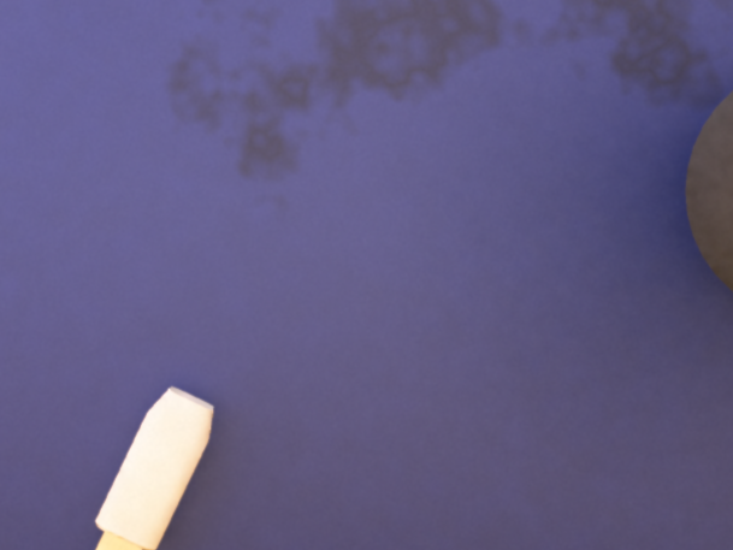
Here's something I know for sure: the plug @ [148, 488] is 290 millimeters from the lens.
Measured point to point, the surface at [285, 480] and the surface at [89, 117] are 83 millimeters apart.
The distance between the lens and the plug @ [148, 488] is 290 millimeters.
